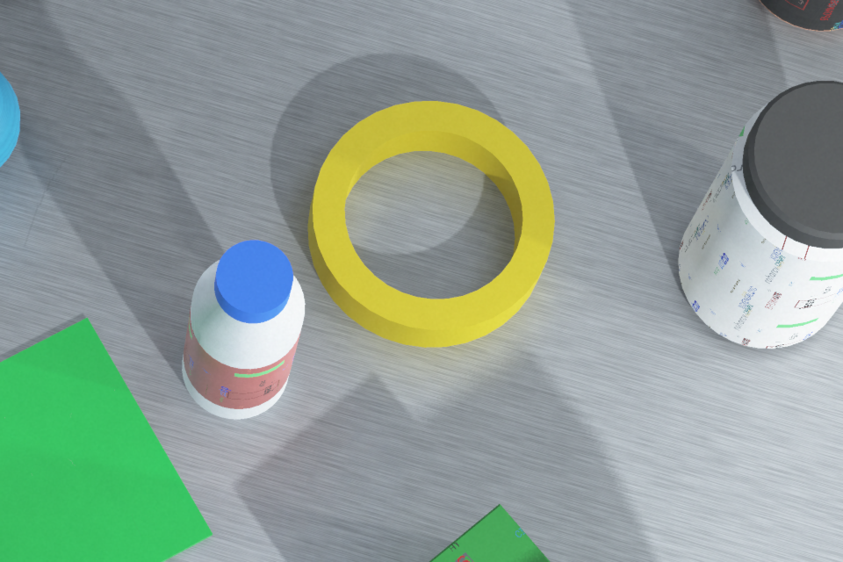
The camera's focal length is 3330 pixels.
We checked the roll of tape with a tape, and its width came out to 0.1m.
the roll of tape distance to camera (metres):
1.39
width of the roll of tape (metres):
0.1
